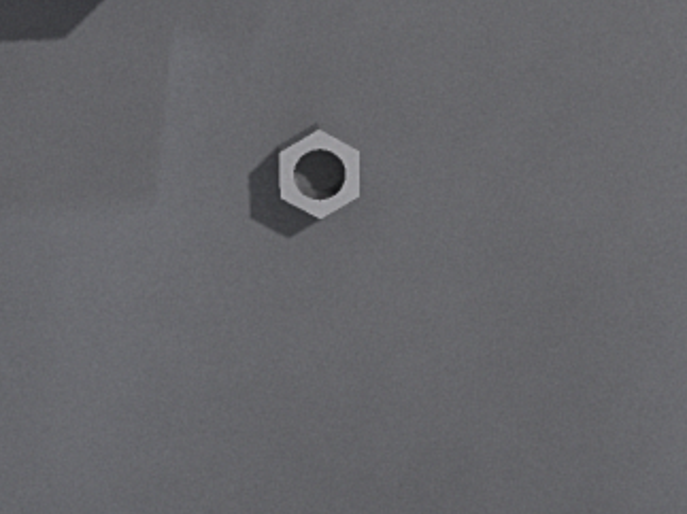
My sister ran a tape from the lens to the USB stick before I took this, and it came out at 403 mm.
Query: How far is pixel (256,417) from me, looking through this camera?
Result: 287 mm
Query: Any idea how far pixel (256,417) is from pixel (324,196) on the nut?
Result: 54 mm
